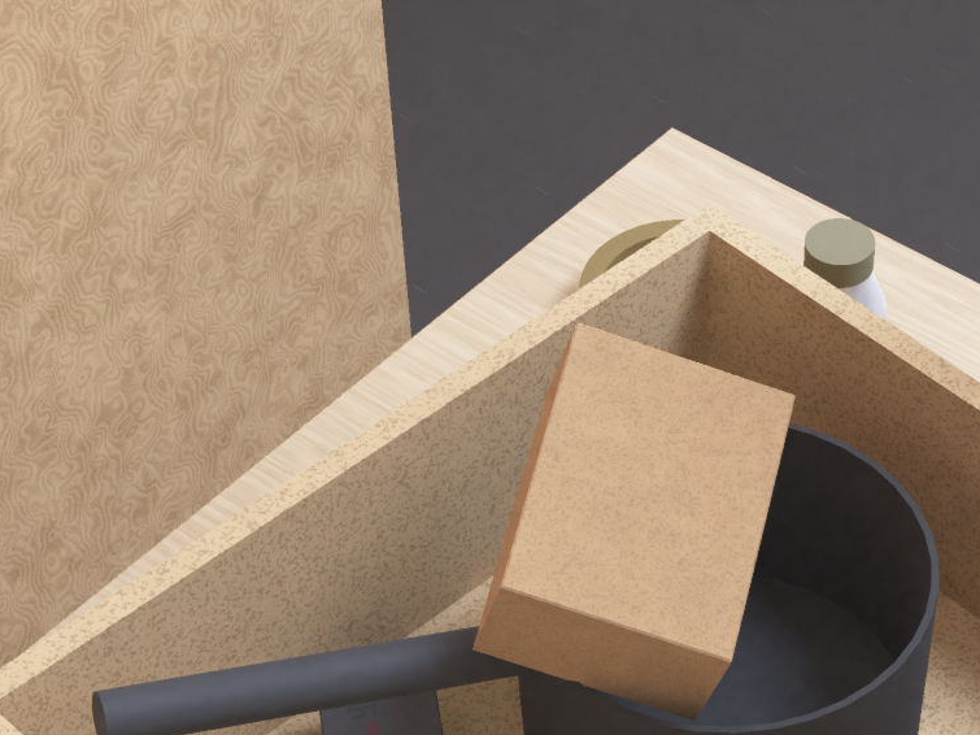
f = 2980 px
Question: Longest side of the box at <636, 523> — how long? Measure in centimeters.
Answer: 13.1

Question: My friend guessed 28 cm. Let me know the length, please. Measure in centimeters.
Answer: 13.1

